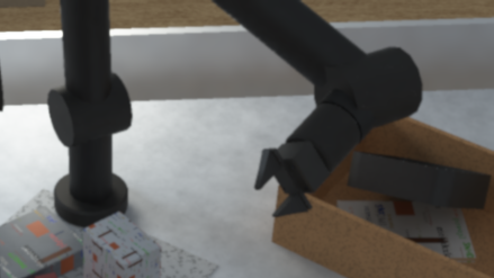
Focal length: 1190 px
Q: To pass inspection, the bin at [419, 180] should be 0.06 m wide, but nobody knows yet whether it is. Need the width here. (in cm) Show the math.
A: Distance from the camera ≈ 187.1 cm
Edges: (414, 201), (422, 161)
Span in the image = √((422 - 414)² + (201 - 161)²) = 41 px
Real span = distance from the camera · span in the image / focal length = 187.1 · 41 / 1190 = 6.4 cm
